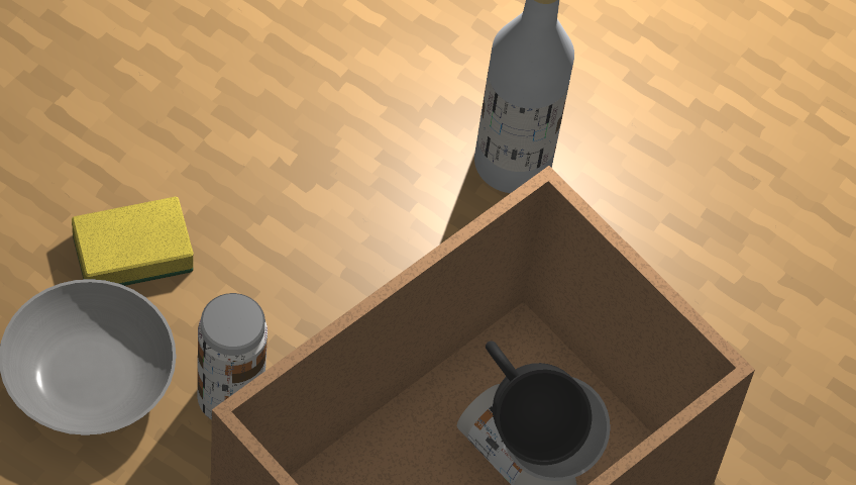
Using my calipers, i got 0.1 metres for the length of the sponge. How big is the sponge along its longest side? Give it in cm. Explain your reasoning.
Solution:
True span = 10.0 cm (from the question)
So the length is 10.0 cm.
